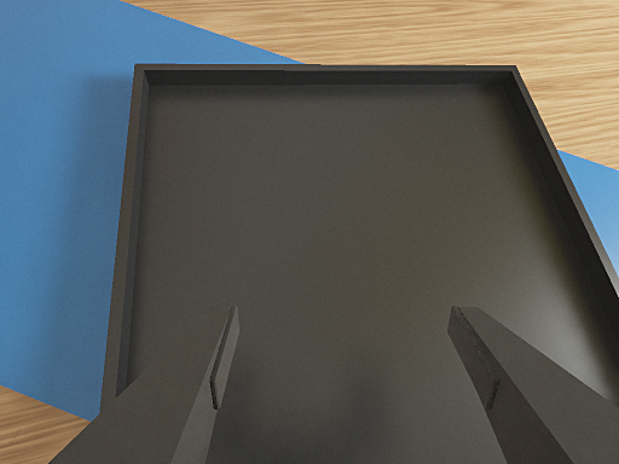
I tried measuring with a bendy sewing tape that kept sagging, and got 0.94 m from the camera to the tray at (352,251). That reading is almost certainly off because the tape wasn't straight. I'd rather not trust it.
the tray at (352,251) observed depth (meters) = 0.18
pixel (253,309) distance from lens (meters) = 0.16
